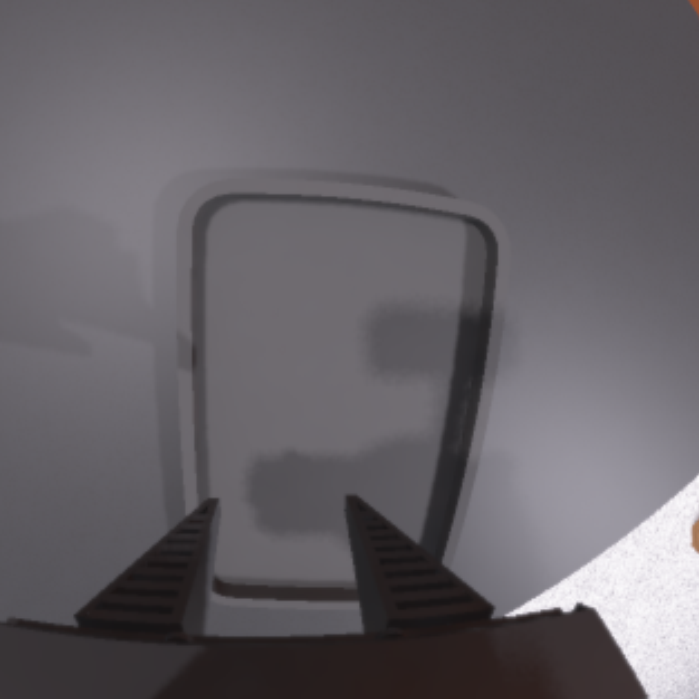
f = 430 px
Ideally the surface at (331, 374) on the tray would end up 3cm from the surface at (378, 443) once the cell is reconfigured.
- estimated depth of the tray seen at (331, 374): 17cm
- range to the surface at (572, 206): 18cm
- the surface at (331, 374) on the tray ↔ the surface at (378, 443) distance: 4cm
